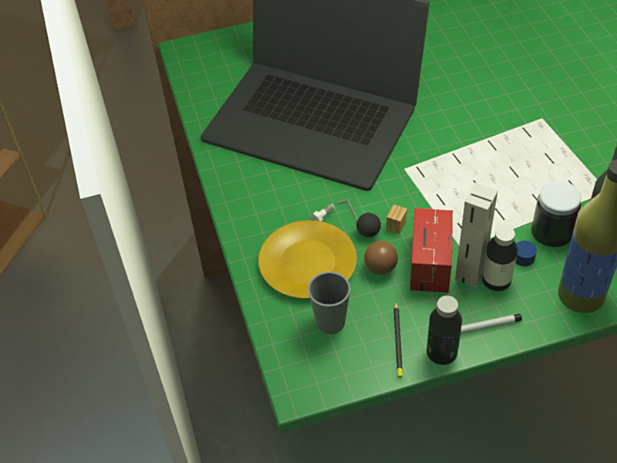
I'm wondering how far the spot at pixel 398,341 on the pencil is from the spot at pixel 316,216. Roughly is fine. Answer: approximately 1 foot
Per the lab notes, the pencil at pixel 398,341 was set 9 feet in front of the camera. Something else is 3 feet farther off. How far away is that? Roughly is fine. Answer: 12 feet
